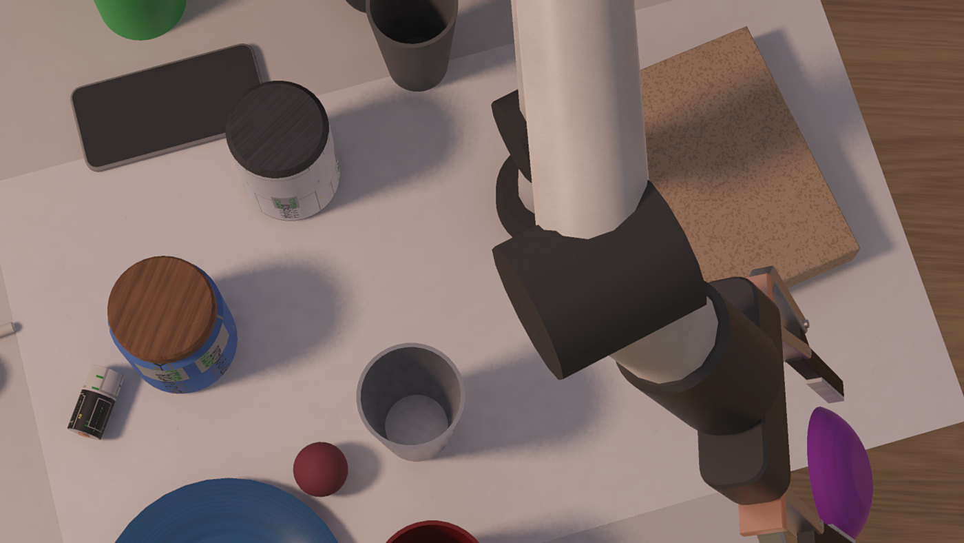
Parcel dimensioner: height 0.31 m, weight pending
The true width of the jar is 0.08 m.
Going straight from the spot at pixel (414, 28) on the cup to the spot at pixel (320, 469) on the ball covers 0.35 m.
